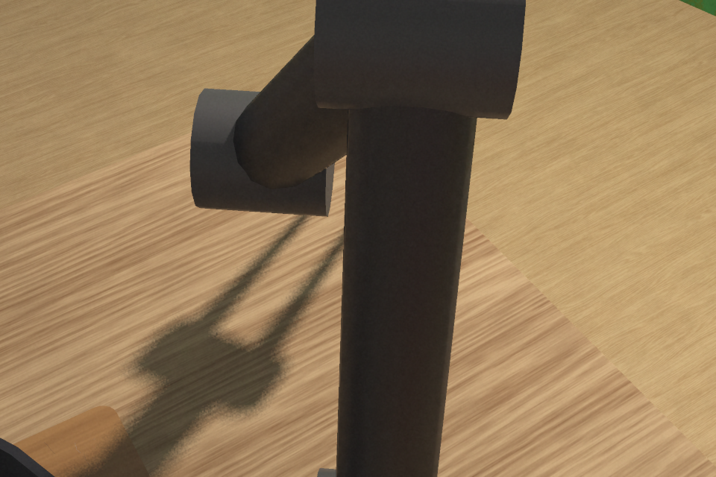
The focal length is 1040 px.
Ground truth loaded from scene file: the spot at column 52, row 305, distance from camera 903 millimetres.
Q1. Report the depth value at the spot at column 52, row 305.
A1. 903 millimetres

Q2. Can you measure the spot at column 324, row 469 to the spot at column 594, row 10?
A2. 2250 millimetres

